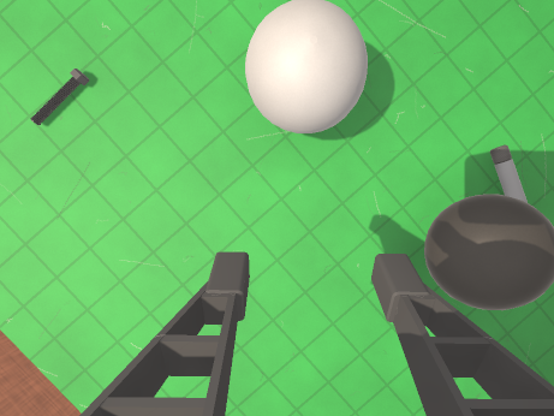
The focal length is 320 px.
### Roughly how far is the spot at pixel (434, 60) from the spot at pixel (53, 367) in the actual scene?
Approx. 33 cm

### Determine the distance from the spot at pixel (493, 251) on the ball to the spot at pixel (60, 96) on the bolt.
Approx. 26 cm

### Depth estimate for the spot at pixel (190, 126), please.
Approx. 22 cm

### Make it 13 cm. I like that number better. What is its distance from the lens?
Approx. 22 cm

